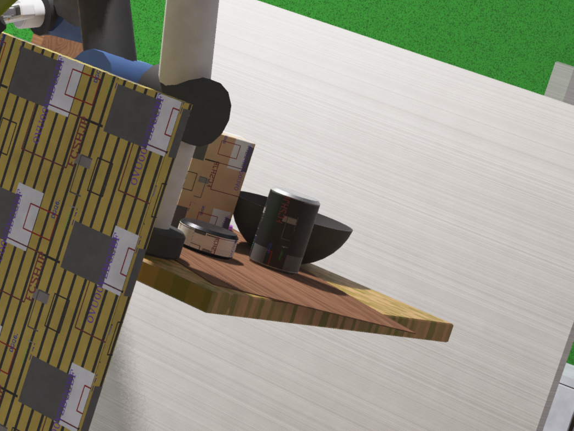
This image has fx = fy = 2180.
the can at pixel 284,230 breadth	7 centimeters.
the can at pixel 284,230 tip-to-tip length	12 centimeters.
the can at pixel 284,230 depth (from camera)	305 centimeters.
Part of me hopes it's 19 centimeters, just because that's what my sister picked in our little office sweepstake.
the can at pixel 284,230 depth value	305 centimeters.
